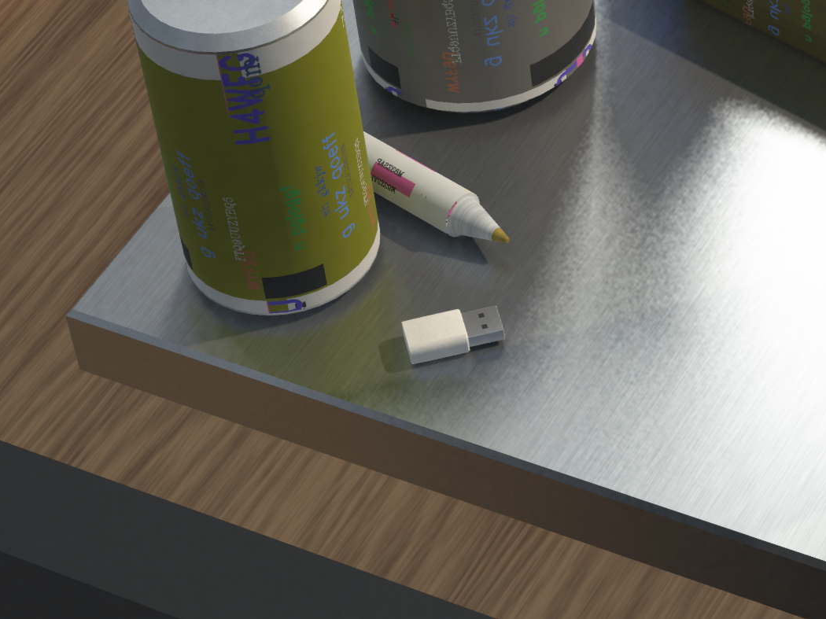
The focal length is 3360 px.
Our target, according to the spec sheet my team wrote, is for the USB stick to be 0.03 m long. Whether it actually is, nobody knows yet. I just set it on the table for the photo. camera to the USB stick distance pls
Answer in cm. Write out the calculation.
Real size: about 3.2 cm
Endpoints: (406, 343), (501, 321)
Apparent size = sqrt((501 - 406)^2 + (343 - 321)^2) = 98 px
Depth = focal length * real size / apparent size = 3360 * 3.2 / 98 = 109.7 cm
